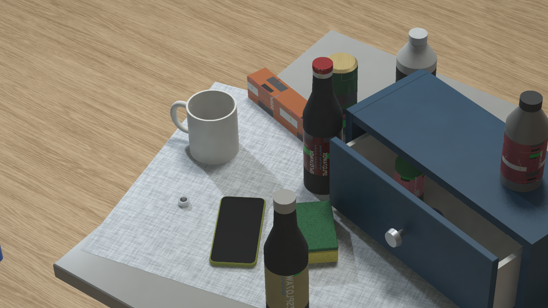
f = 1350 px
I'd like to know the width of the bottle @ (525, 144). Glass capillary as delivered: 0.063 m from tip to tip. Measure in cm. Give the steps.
Depth: about 180.0 cm
Endpoints: (504, 138), (547, 144)
Size in pixels = sqrt((547 - 504)^2 + (144 - 138)^2) = 43 px
True size = depth * size in pixels / focal length = 180.0 * 43 / 1350 = 5.7 cm
